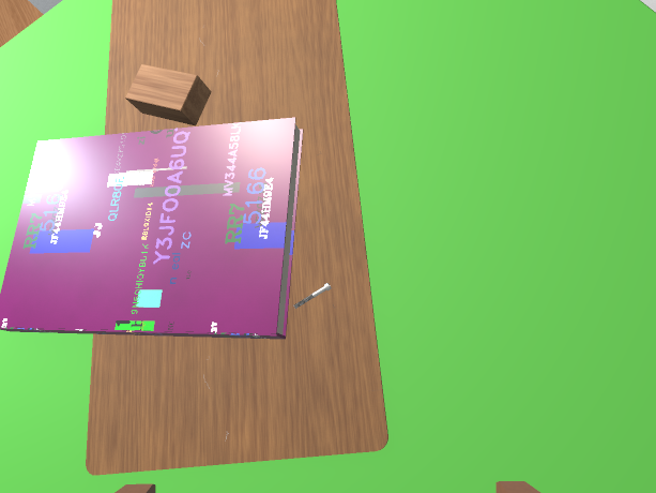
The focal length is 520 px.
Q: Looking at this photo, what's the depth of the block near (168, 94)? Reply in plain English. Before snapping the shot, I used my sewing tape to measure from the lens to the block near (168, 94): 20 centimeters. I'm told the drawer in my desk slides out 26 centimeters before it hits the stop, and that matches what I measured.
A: According to the information above, 20 centimeters.
